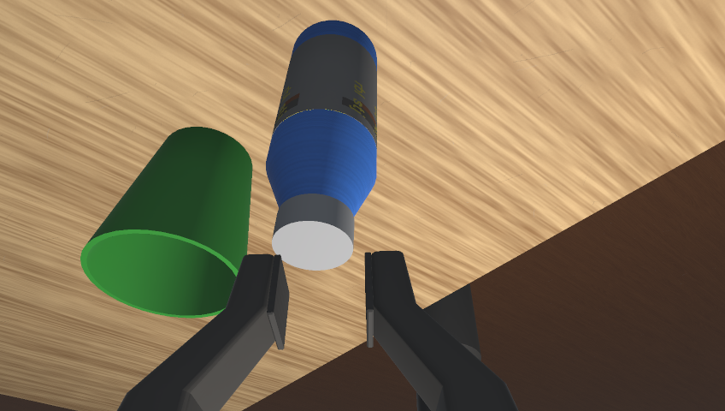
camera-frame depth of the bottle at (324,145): 7 inches
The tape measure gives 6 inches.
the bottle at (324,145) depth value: 6 inches
